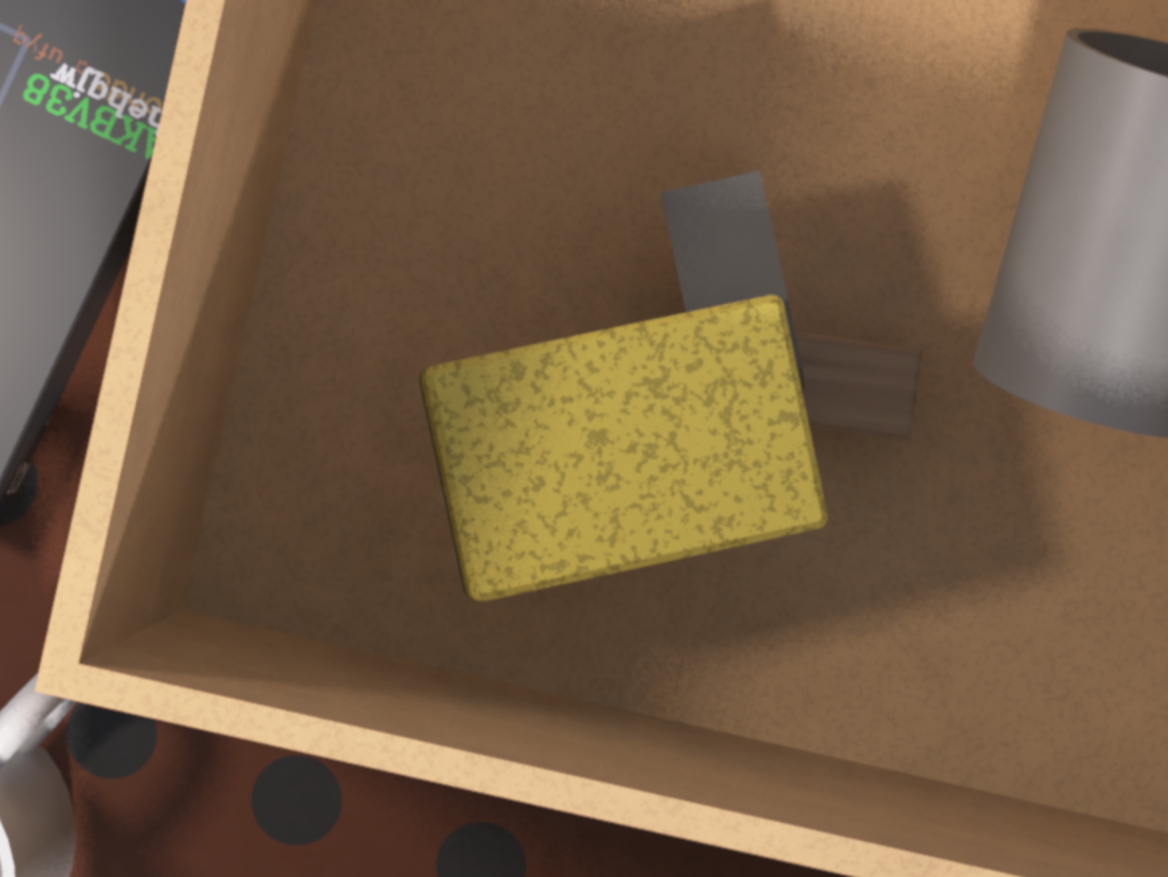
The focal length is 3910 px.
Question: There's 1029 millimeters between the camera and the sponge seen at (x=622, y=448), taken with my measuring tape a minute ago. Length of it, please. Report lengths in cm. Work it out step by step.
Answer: Depth = 102.9 cm (from the question)
Opposite edges: (442, 486), (804, 410)
Span in pixels = √((804 − 442)² + (486 − 410)²) = 370 px
True span = depth × span in pixels / focal length = 102.9 × 370 / 3910 = 9.7 cm
